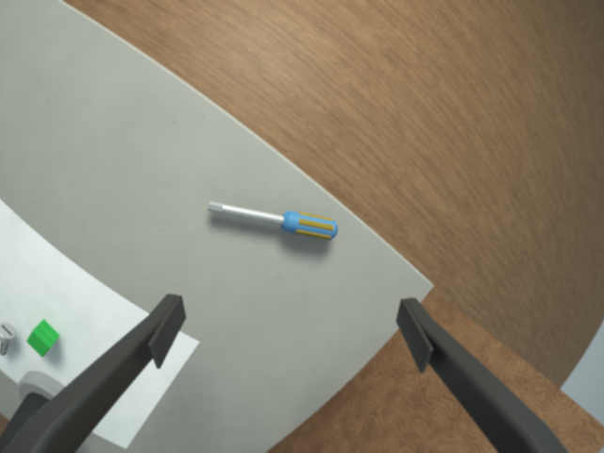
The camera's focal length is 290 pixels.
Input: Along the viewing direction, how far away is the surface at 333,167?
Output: 93.3 cm.
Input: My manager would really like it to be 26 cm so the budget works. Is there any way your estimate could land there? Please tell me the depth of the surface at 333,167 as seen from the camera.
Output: 93.3 cm.
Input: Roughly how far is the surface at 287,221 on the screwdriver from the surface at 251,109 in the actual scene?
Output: 74.7 cm.
